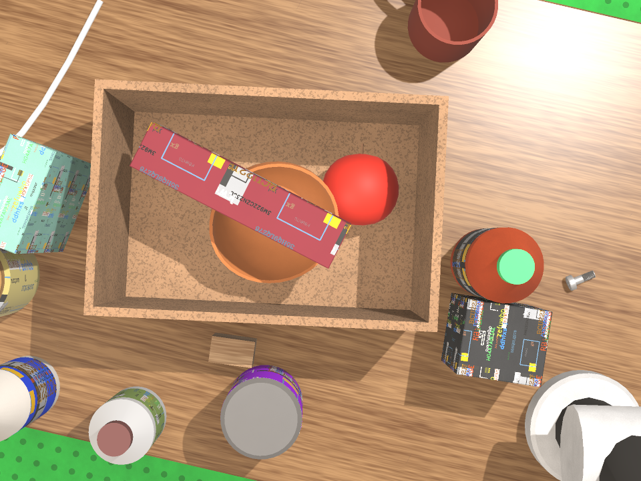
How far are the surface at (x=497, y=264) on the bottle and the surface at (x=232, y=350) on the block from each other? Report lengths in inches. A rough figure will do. 11 inches.
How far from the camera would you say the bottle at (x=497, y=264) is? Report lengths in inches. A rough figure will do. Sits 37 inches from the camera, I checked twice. 37 inches.
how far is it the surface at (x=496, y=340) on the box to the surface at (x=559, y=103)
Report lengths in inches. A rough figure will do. 11 inches.
